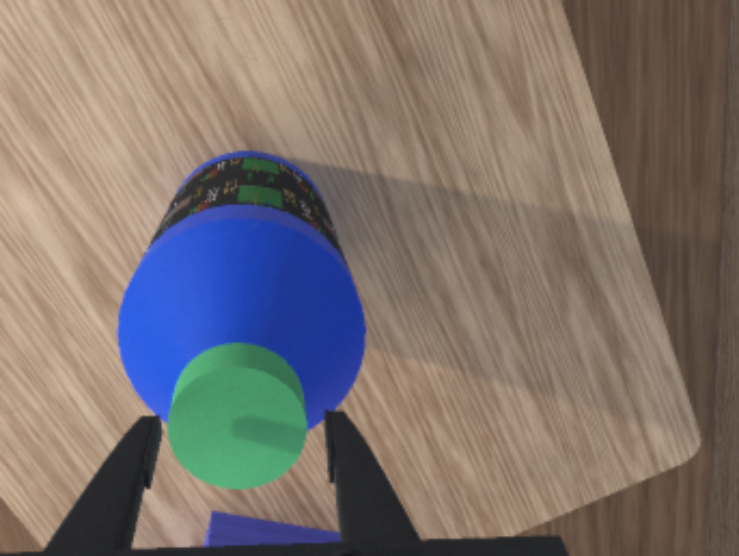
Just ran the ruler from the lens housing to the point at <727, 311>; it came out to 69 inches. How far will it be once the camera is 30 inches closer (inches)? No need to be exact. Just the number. 39
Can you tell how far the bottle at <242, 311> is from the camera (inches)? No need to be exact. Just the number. 9
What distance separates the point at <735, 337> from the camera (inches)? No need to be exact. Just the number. 70
